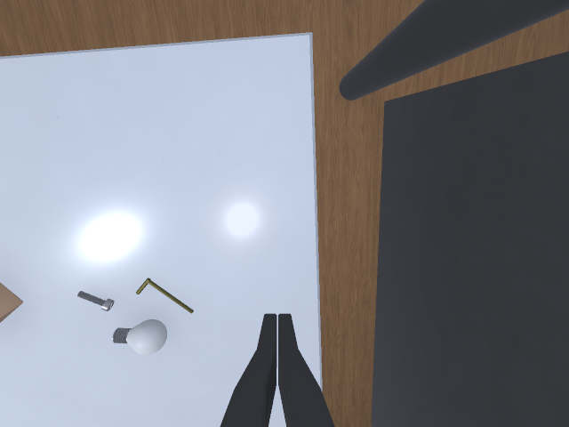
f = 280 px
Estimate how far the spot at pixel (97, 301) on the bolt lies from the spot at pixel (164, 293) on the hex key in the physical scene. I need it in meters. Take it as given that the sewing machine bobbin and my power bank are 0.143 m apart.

The direct distance between the spot at pixel (164, 293) on the hex key and the spot at pixel (97, 301) on the bolt works out to 0.056 m.

